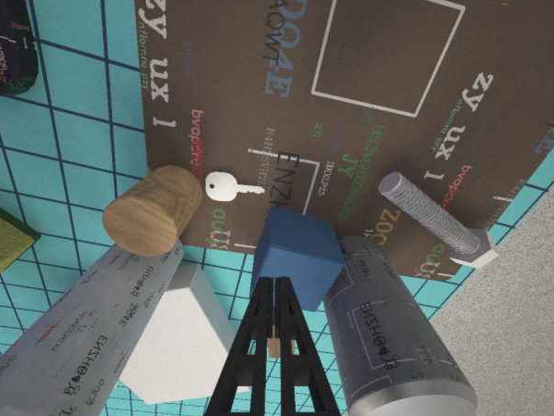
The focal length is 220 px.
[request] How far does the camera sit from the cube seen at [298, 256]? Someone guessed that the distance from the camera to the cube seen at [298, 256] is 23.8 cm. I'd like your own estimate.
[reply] Close to 15 cm.
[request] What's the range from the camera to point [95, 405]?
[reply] 10.7 cm.
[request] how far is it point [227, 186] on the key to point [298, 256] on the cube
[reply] That's roughly 7.9 cm.
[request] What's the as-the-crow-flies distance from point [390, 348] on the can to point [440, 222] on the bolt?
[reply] Around 10.8 cm.
